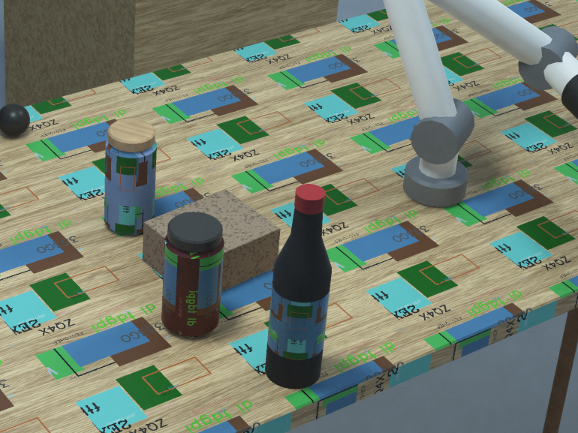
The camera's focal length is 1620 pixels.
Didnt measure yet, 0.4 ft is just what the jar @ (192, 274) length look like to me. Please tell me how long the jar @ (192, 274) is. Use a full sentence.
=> Along its longest axis, the jar @ (192, 274) measures 0.5 ft.
